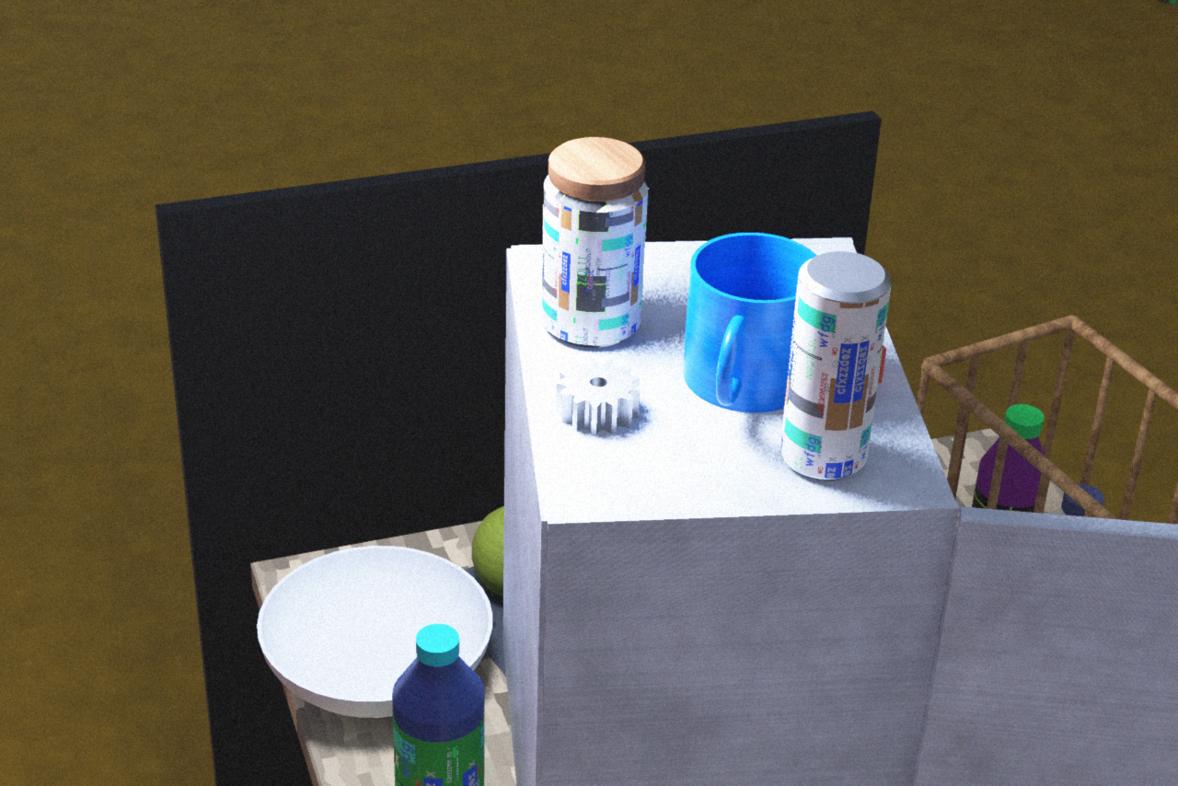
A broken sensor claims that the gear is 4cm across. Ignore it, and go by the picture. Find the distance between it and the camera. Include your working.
Physical size: about 5.1 cm
Edge pixels: (556, 396), (639, 396)
Size in the image = 639 - 556 = 83 px
Focal length: about 2030 px
Distance from the camera = focal length * physical size / size in the image = 2030 * 5.1 / 83 = 124.7 cm
